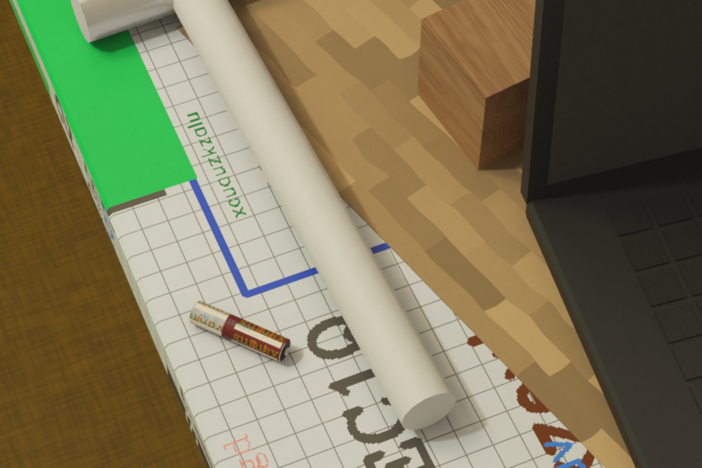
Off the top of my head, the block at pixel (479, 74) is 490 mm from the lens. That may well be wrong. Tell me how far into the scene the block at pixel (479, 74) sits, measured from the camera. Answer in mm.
793
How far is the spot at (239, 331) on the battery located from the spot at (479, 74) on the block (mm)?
154
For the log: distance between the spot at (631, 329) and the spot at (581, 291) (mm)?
28
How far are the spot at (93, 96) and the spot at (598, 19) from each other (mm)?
254
